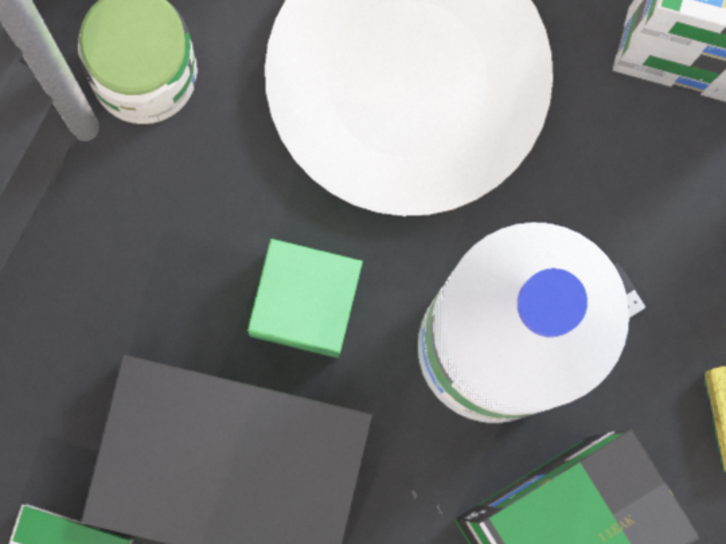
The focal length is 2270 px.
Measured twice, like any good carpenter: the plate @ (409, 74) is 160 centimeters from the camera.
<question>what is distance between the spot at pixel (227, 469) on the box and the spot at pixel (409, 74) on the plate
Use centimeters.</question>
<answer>30.9cm</answer>
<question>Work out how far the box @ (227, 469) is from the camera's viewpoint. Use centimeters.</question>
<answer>152.4cm</answer>
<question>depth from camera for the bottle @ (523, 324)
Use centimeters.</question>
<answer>123cm</answer>
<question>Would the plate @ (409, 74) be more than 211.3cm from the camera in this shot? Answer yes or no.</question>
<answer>No</answer>
